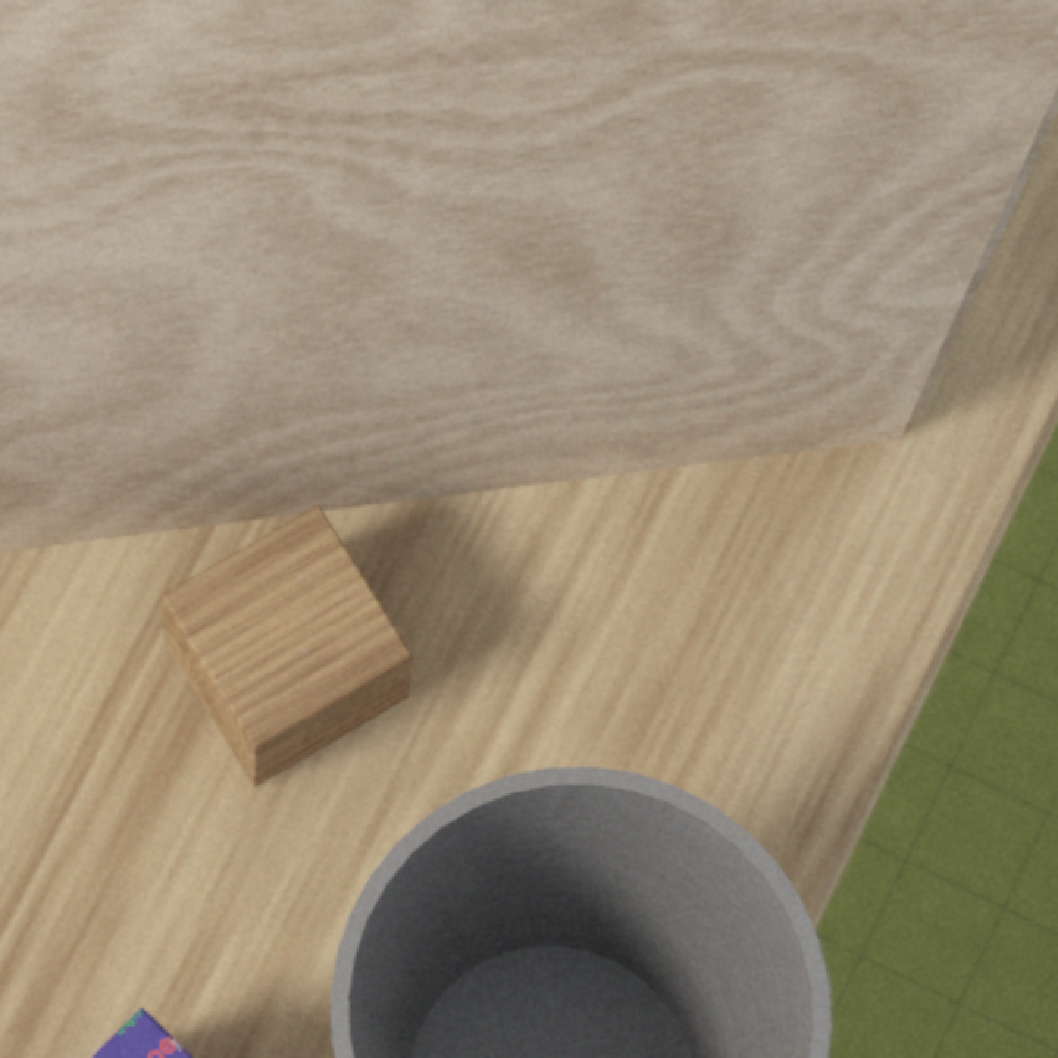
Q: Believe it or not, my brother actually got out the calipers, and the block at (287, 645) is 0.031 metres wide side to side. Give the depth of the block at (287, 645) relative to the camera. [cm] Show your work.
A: Actual size = 3.1 cm (as stated)
Edges: (200, 697), (373, 593)
Apparent size = sqrt((373 - 200)^2 + (697 - 593)^2) = 202 px
Focal length: about 5240 px
Depth = focal length * actual size / apparent size = 5240 * 3.1 / 202 = 80.4 cm
